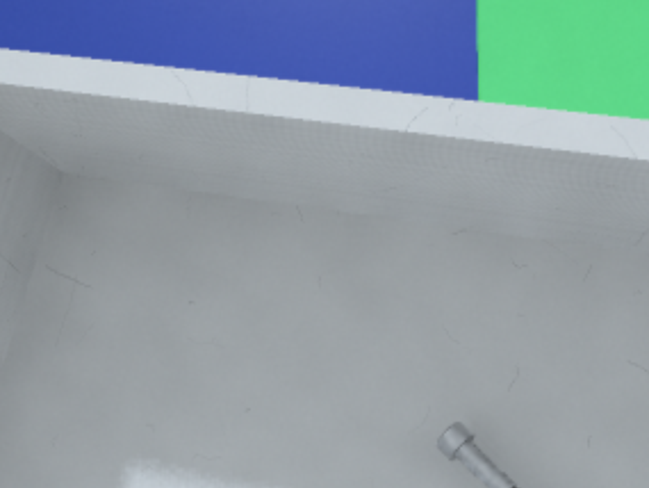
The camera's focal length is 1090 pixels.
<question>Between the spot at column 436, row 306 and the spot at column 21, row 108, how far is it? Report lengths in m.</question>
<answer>0.082 m</answer>
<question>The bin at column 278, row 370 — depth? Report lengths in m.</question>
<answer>0.212 m</answer>
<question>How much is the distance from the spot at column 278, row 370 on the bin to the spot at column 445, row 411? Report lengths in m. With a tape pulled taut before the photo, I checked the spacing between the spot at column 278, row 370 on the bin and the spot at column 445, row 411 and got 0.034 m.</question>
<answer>0.034 m</answer>
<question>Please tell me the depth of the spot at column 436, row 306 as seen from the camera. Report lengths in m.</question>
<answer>0.208 m</answer>
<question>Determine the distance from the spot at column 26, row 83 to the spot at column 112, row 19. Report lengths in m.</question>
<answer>0.068 m</answer>
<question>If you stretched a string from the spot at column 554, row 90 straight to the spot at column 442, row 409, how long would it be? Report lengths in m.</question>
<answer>0.068 m</answer>
